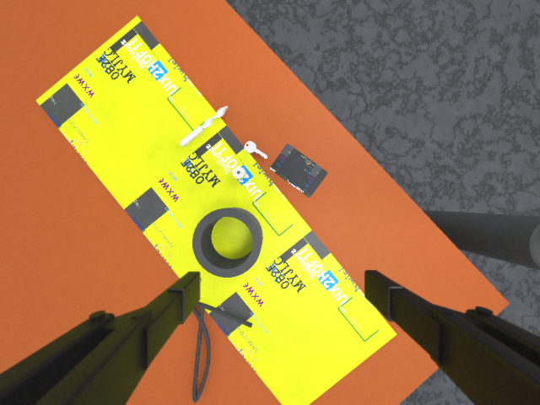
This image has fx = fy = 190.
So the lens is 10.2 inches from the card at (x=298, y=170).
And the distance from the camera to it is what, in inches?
10.2 inches
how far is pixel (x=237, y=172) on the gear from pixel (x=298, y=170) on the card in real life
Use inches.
About 3.2 inches
